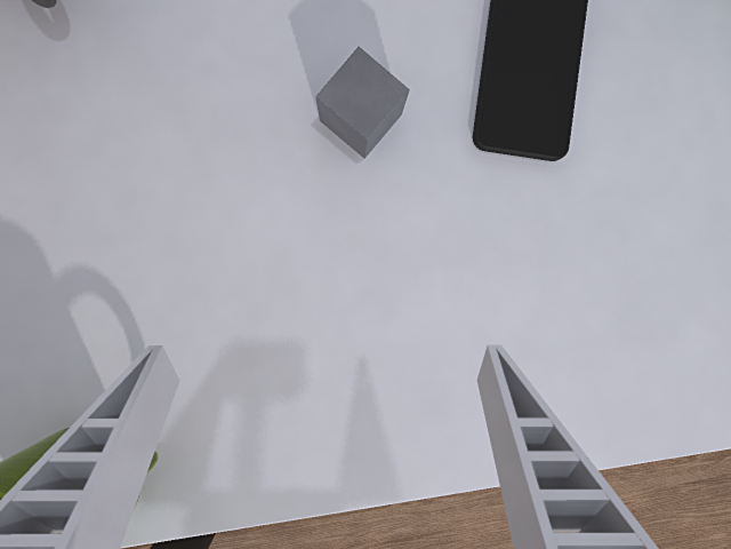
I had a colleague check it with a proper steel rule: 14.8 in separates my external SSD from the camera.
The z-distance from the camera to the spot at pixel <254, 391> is 11.9 in.
